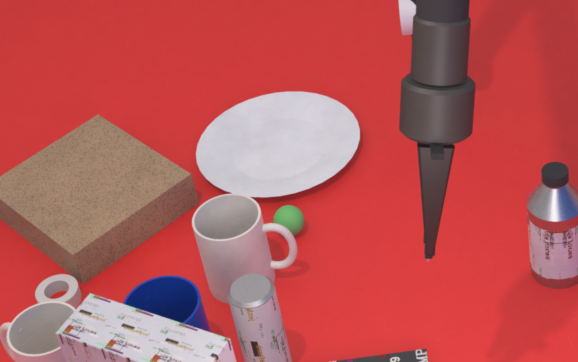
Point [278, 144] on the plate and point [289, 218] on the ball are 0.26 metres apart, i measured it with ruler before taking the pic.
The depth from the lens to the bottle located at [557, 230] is 2.02 metres.
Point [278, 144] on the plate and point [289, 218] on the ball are 0.26 metres apart.
